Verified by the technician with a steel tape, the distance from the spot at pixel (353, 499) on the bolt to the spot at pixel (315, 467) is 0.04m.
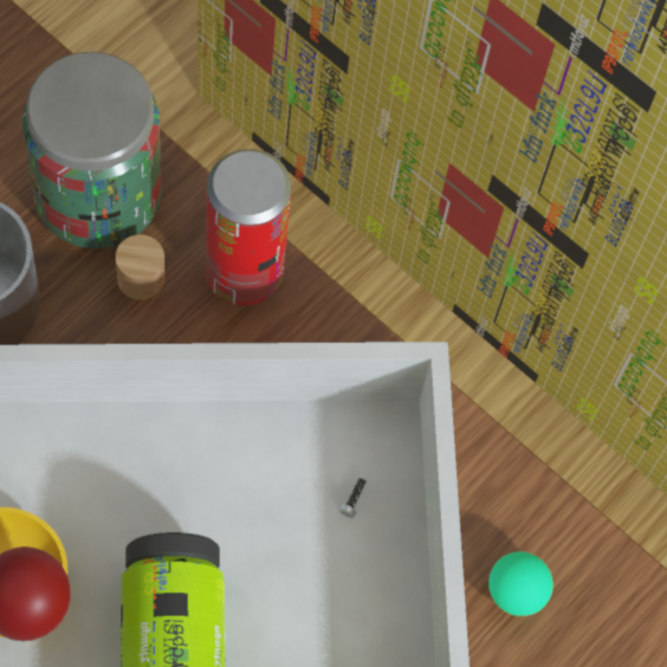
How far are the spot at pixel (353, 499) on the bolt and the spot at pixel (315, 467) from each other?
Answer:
0.04m
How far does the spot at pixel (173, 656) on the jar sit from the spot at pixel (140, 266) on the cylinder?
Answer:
0.31m
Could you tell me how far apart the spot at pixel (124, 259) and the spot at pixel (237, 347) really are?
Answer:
0.13m
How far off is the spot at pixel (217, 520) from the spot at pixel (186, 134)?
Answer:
1.18m
